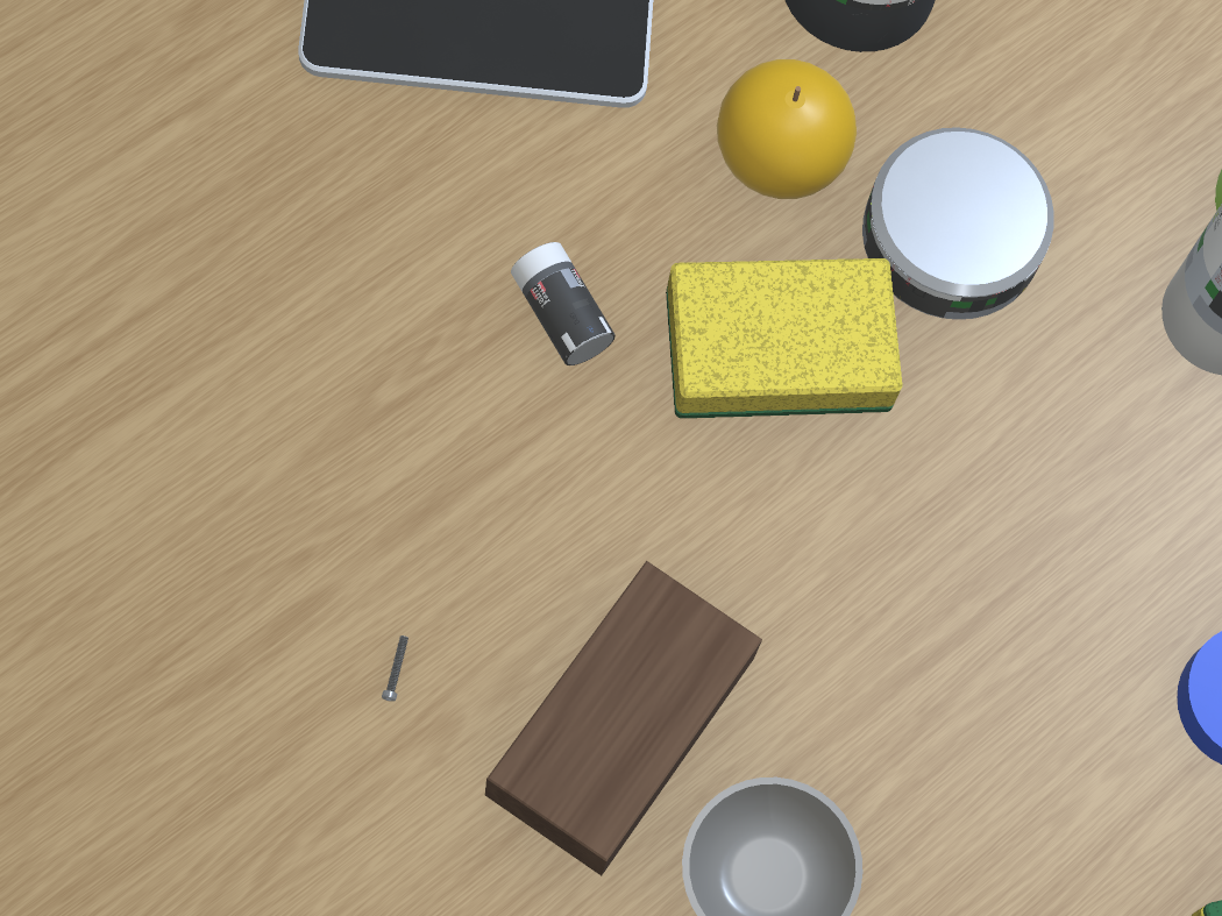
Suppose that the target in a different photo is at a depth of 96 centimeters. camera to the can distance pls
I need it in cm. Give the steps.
Physical size ≈ 8.4 cm
Edges: (873, 185), (1040, 261)
Size in pixels = √((1040 - 873)² + (261 - 185)²) = 183 px
Focal length ≈ 2610 px
Distance = focal length × physical size / size in pixels = 2610 × 8.4 / 183 = 119.8 cm
